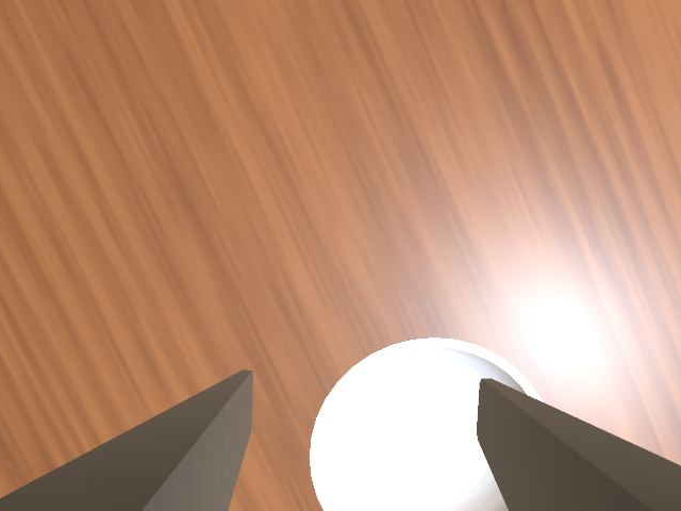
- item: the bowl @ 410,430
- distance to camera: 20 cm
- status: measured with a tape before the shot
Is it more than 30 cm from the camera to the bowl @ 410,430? no
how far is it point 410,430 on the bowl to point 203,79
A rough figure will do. 15 cm
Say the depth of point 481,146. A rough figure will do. 19 cm
